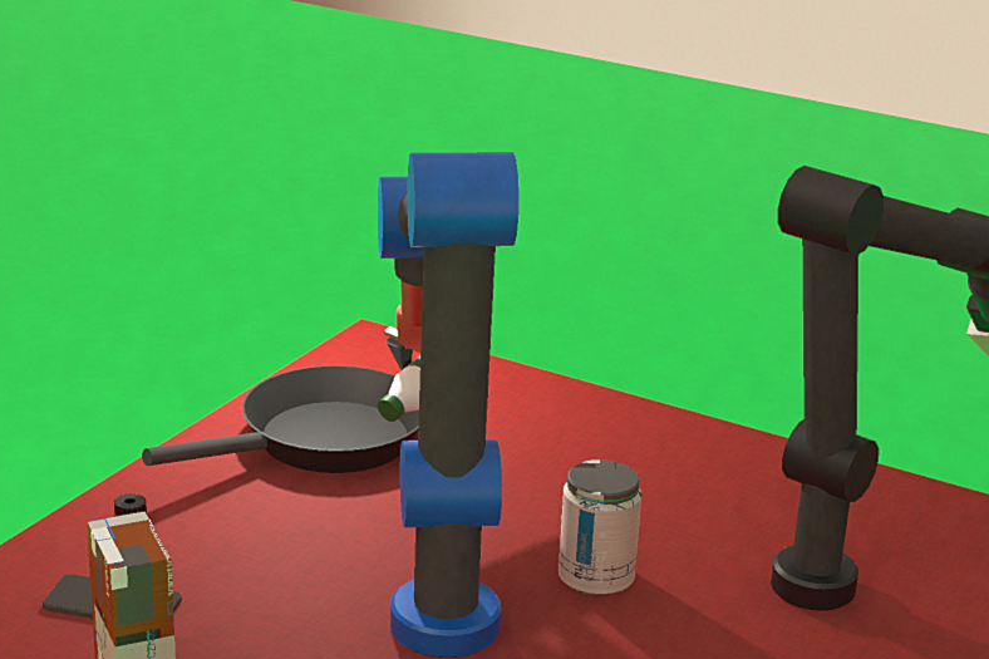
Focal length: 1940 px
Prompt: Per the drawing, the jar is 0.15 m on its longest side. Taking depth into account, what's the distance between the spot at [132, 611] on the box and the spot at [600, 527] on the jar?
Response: 0.53 m.

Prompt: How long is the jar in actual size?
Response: 0.15 m.

